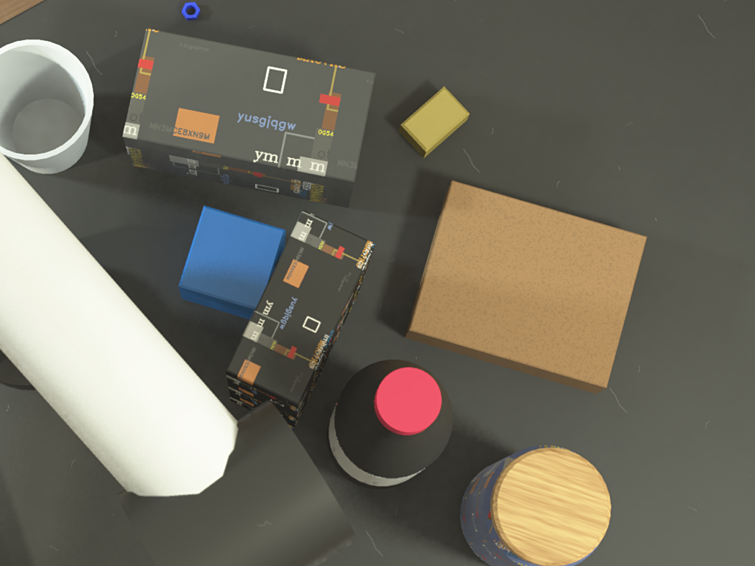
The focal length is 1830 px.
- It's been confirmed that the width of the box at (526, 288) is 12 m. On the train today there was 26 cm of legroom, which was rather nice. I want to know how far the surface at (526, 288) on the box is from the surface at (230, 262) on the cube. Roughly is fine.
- 17 cm.
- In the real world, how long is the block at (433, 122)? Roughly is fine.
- 4 cm.
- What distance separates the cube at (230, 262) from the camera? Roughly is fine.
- 104 cm.
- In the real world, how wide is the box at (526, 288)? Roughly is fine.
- It looks closer to 12 cm, so I'd double-check that 12 m.
